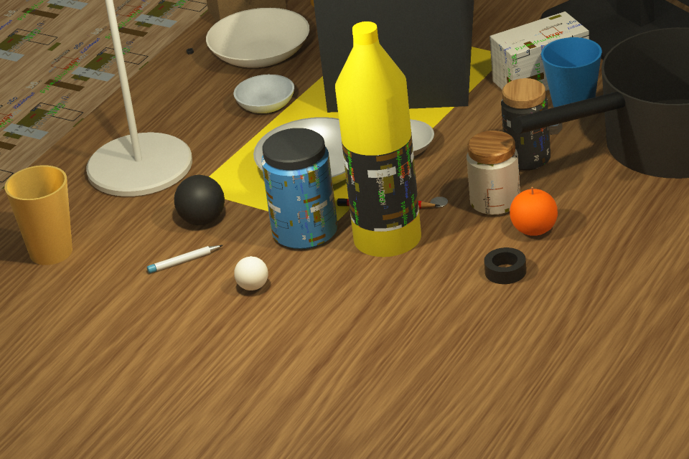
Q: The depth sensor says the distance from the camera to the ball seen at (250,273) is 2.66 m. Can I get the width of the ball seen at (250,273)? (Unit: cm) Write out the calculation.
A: Distance ≈ 266.0 cm (from the question)
Edges: (234, 273), (268, 273)
Size in the image = 268 − 234 = 34 px
Focal length ≈ 2130 px
Real size = distance × size in the image / focal length = 266.0 × 34 / 2130 = 4.2 cm
